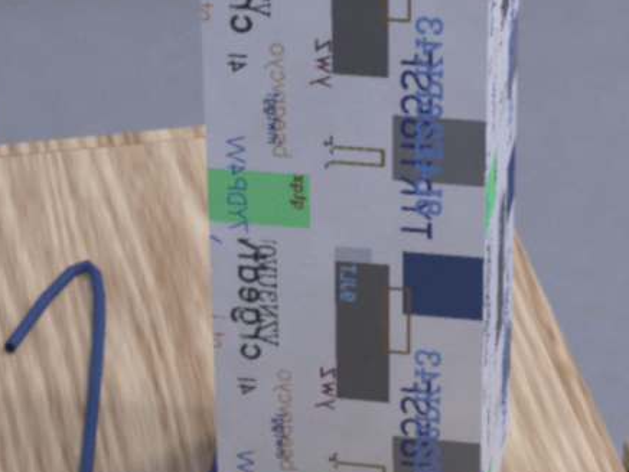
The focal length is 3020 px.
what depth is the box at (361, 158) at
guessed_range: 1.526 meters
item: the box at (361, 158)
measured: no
0.818 meters
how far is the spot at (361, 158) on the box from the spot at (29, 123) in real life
3.148 meters
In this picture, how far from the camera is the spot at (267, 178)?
0.827 meters
